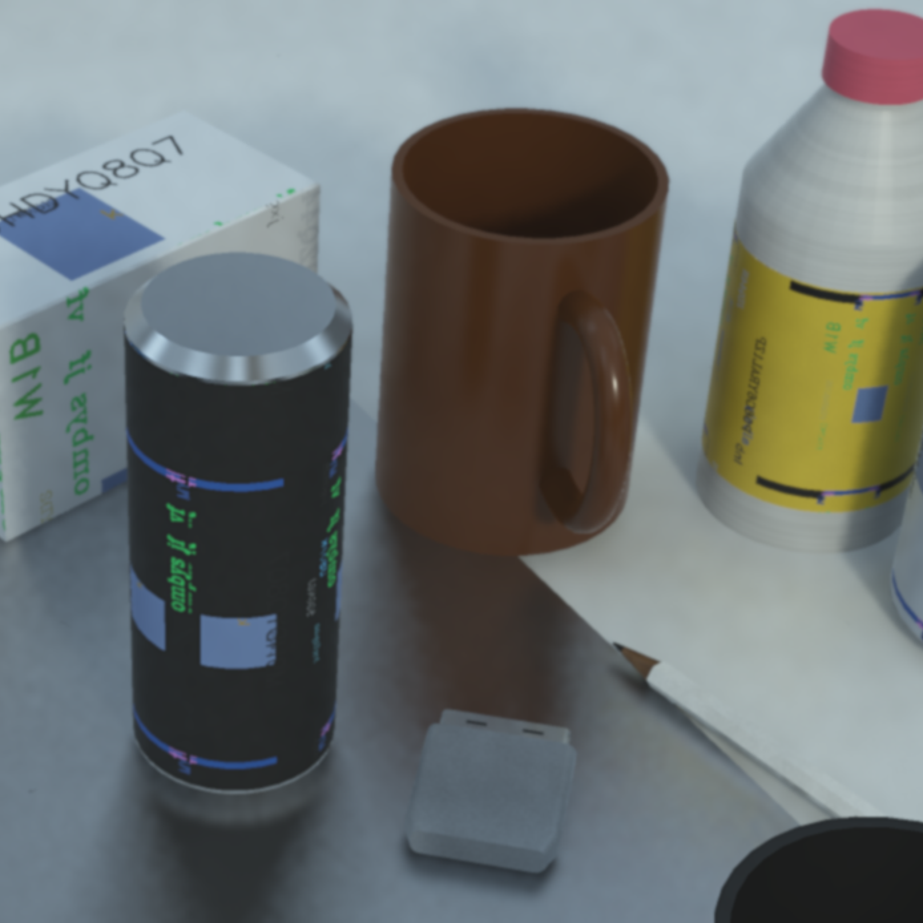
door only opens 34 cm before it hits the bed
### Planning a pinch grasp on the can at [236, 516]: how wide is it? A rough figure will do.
Probably around 5 cm.

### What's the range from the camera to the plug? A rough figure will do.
The depth is 63 cm.

